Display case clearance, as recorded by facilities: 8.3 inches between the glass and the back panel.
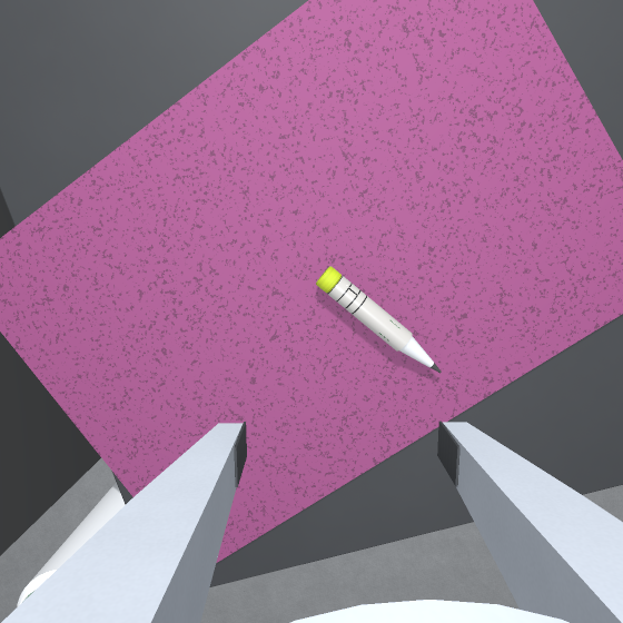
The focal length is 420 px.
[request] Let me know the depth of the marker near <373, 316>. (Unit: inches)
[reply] 11 inches.
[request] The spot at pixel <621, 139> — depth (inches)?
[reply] 11 inches.
